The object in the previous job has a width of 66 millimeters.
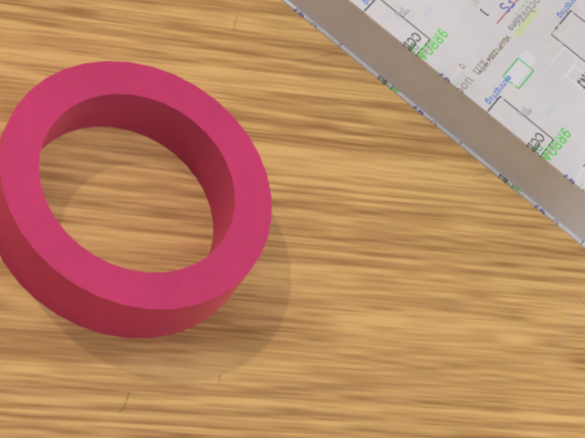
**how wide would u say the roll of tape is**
Around 104 millimeters across.

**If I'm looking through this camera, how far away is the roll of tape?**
731 millimeters from the camera.

